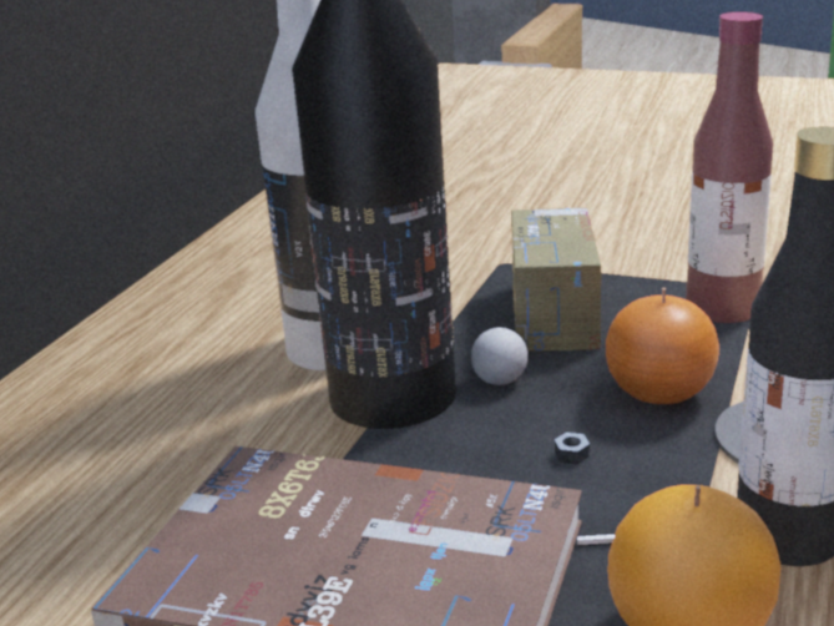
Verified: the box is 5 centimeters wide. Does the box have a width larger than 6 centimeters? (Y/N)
N.

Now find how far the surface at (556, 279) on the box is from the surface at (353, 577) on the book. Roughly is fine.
24 centimeters

